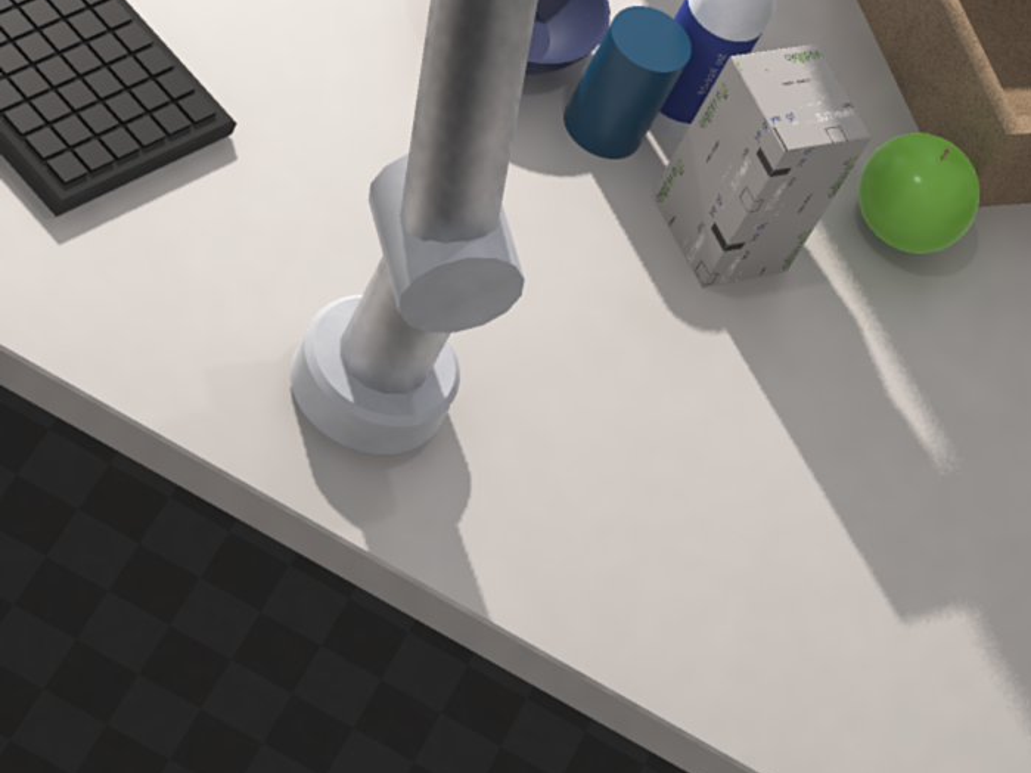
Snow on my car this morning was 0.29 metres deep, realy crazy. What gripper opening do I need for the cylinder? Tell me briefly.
Maybe 0.05 metres.
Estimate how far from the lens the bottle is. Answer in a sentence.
That's 2.29 metres.
